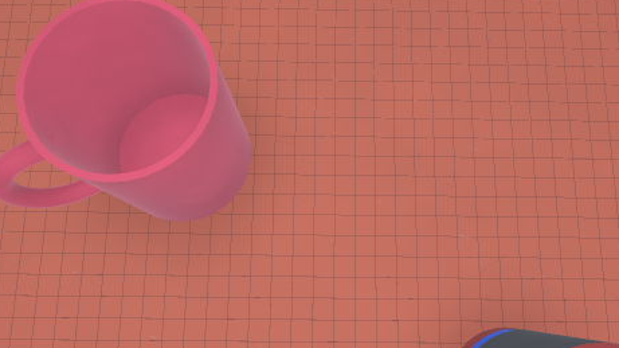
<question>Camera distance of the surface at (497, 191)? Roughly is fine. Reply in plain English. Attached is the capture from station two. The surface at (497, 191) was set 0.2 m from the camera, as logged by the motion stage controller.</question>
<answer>The distance between the lens and the surface at (497, 191) is 0.2 m.</answer>
